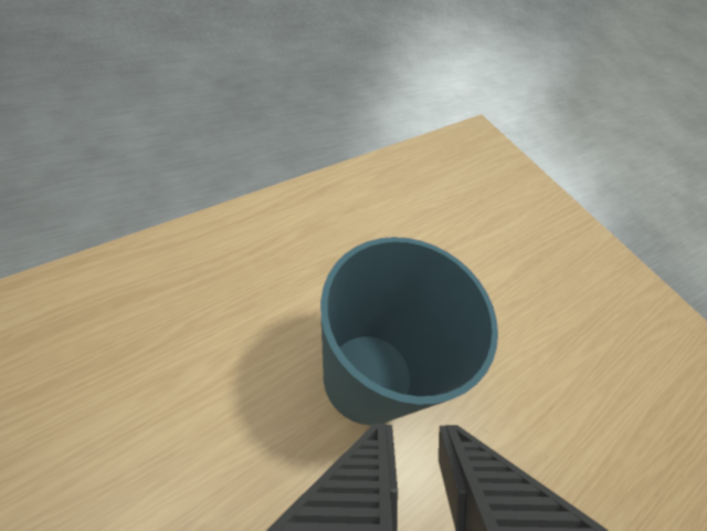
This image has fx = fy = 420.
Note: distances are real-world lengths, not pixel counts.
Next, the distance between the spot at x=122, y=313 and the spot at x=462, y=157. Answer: 12.3 in
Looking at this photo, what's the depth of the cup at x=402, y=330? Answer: 10.1 in
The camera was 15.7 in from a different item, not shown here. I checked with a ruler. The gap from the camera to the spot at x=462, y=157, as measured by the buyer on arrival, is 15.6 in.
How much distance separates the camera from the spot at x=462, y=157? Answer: 15.6 in
